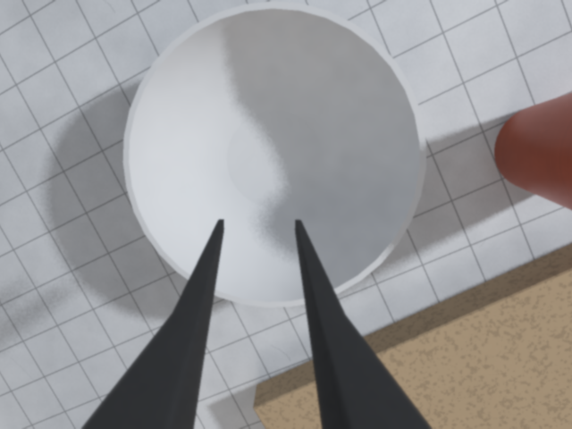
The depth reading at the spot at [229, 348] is 27cm.
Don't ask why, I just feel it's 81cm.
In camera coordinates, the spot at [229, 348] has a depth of 27cm.
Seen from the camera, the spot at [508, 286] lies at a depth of 24cm.
